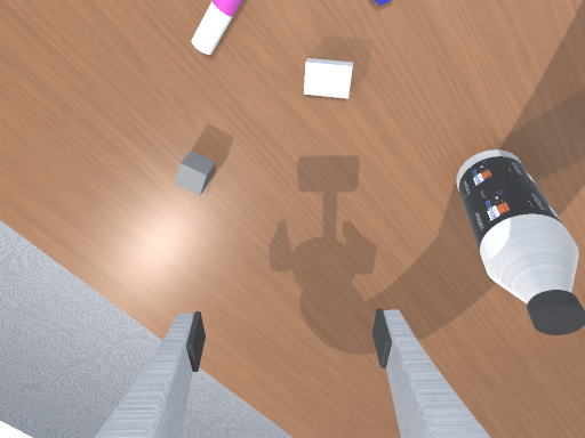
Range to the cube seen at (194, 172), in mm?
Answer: 409 millimeters
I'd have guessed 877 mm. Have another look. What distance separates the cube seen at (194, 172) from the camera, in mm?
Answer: 409 millimeters
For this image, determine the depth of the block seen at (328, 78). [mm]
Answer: 338 millimeters
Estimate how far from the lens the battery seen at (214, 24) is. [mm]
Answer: 324 millimeters
